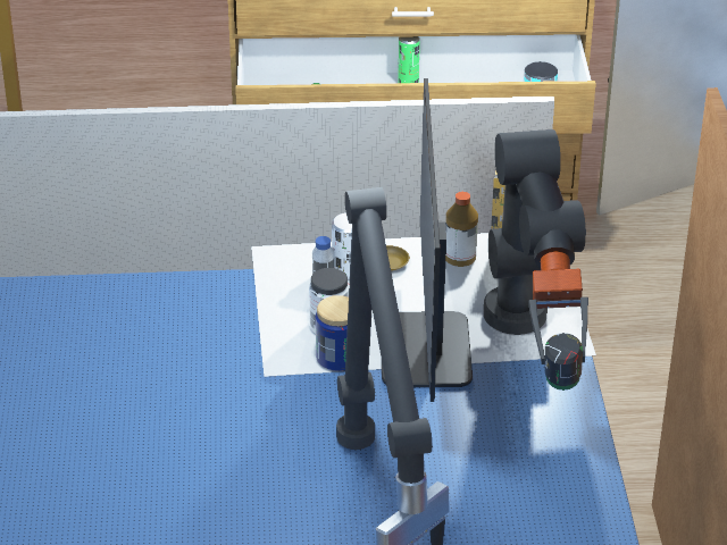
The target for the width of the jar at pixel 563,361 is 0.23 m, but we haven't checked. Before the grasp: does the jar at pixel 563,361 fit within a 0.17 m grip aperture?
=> Yes.
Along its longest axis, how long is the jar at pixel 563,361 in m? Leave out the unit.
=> 0.1
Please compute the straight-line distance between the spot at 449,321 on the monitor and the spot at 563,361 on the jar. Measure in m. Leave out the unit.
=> 0.46
